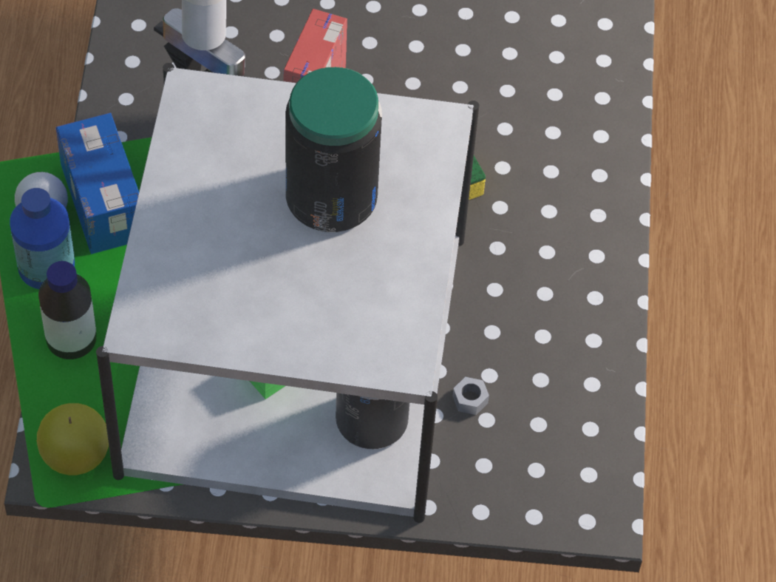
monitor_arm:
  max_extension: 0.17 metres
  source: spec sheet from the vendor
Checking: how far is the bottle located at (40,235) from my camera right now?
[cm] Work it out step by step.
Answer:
Physical size ≈ 5.9 cm
Endpoints: (13, 242), (70, 232)
Size in pixels = √((70 − 13)² + (242 − 232)²) = 58 px
Focal length ≈ 2360 px
Distance from the camera = focal length × physical size ÷ size in pixels = 2360 × 5.9 ÷ 58 = 240.1 cm
